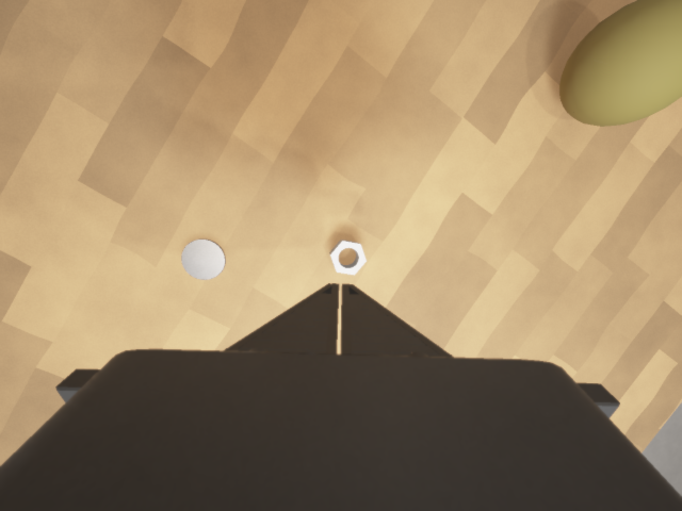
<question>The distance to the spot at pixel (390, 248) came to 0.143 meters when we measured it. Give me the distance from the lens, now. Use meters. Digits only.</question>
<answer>0.143</answer>
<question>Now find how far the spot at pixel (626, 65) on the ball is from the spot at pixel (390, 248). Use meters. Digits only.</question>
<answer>0.122</answer>
